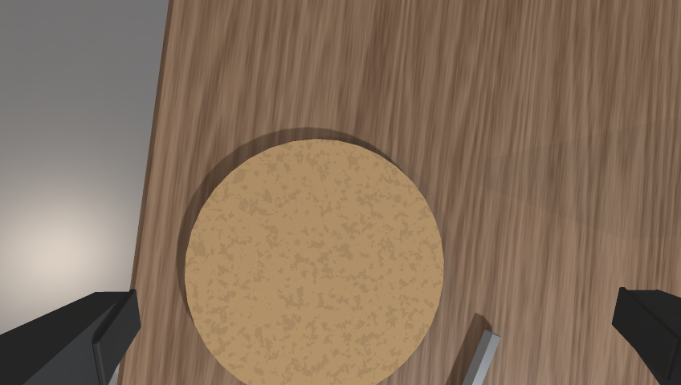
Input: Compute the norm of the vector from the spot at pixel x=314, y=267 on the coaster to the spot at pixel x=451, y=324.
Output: 60 mm
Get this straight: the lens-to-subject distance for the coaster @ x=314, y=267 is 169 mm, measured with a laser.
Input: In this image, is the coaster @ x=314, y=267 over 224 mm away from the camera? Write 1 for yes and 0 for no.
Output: 0
